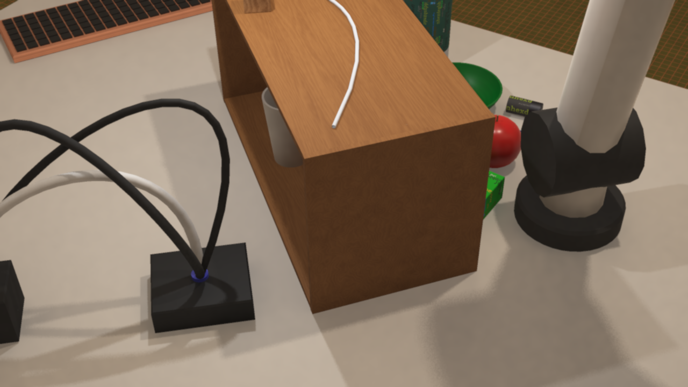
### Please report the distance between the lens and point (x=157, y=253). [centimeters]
about 110.4 centimeters

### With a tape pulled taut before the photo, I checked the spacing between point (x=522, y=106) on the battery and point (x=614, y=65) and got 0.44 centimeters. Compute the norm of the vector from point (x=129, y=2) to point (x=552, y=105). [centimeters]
about 75.5 centimeters

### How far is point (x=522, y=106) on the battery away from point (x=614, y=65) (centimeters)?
About 38.4 centimeters, going by the photo. Is 0.44 centimeters a typo?

